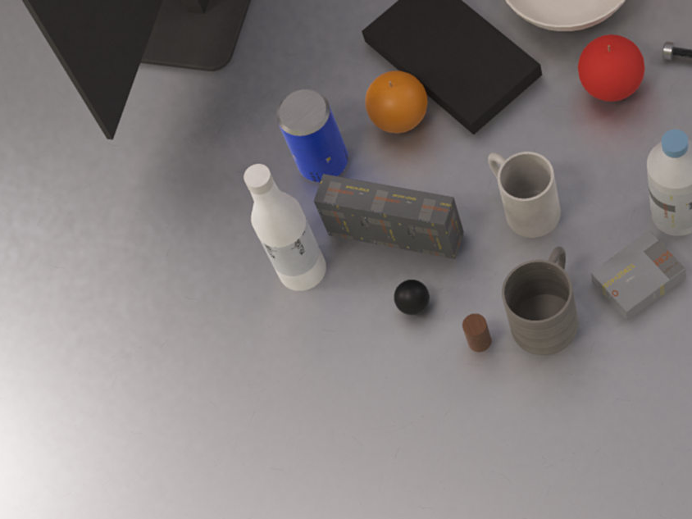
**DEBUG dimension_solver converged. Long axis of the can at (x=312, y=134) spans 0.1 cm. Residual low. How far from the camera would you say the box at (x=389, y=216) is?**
2.1 m.

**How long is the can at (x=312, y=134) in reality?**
Roughly 0.1 m. The 0.1 cm figure must have the wrong number or unit.

